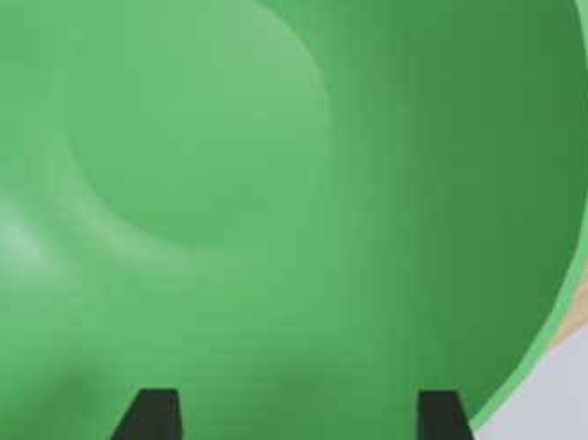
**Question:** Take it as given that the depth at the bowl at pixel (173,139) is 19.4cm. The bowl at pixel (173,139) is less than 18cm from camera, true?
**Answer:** no

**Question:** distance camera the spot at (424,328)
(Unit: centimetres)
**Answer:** Seen from the camera, the spot at (424,328) lies at a depth of 17.7cm.

